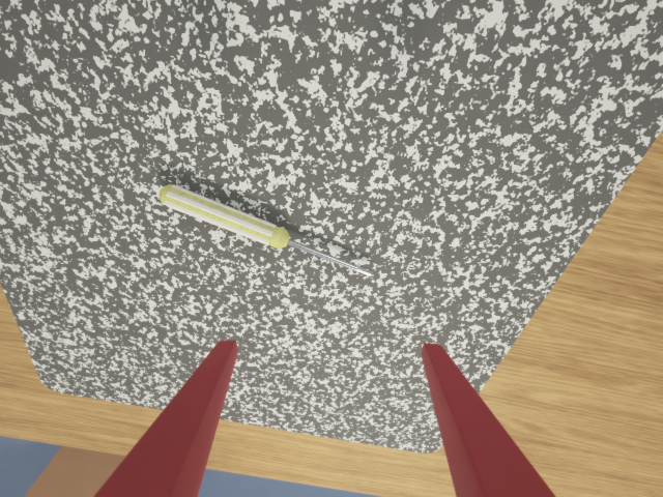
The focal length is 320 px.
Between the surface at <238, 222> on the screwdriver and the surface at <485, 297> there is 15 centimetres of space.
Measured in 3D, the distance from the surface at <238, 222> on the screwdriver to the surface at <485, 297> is 15 centimetres.
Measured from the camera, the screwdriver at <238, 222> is 16 centimetres away.
